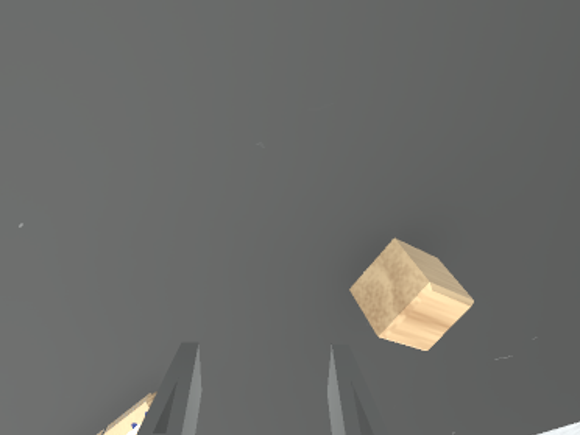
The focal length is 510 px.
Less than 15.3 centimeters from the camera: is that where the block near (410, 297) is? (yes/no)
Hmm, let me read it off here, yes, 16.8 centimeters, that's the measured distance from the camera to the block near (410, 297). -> no
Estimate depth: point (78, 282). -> 14.9 centimeters
